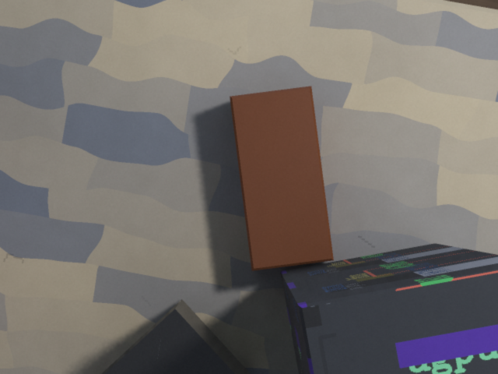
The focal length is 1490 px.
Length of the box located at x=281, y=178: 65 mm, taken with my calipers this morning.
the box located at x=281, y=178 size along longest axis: 65 mm
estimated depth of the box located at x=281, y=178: 554 mm
